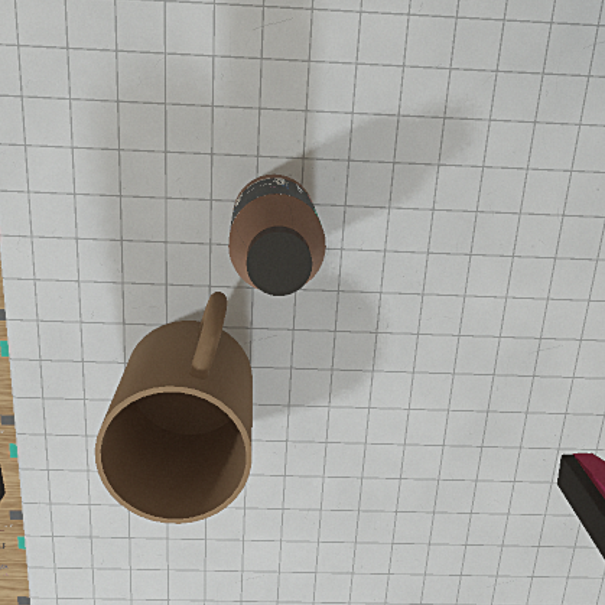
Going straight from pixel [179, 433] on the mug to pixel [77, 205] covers 15.9 centimetres.
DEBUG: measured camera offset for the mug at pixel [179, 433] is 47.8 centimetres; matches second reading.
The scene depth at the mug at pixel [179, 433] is 47.8 centimetres.
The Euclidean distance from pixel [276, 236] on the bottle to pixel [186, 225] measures 12.5 centimetres.
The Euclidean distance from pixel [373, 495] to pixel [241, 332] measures 15 centimetres.
